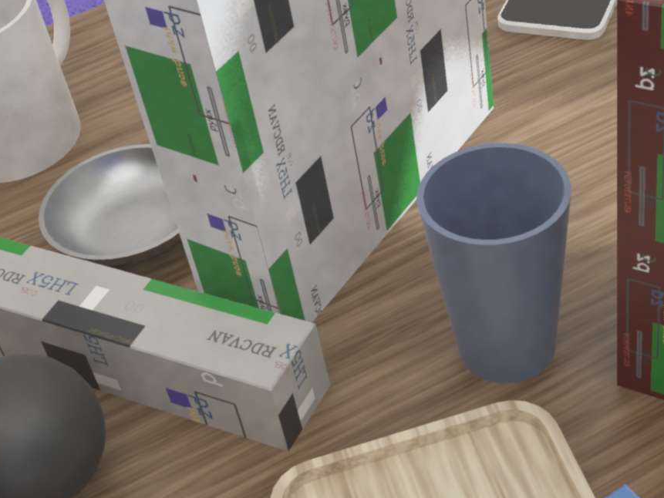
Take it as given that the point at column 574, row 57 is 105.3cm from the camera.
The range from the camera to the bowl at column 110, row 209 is 99.3cm.
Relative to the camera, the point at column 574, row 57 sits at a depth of 105.3cm.
